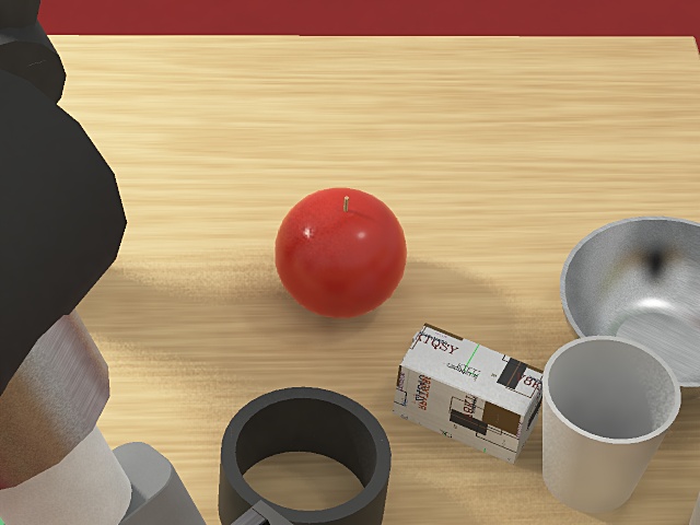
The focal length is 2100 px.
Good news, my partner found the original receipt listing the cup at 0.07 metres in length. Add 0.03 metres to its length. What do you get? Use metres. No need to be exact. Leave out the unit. 0.1
